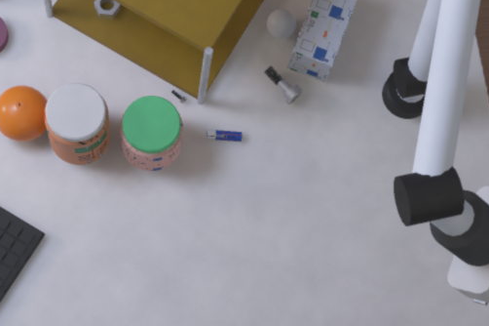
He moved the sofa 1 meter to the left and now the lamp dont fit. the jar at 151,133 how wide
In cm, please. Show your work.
Distance from the camera ~ 157.1 cm
Endpoints: (120, 133), (181, 133)
Size in pixels = 181 - 120 = 61 px
Focal length ~ 1170 px
Physical size = distance from the camera * size in pixels / focal length = 157.1 * 61 / 1170 = 8.2 cm
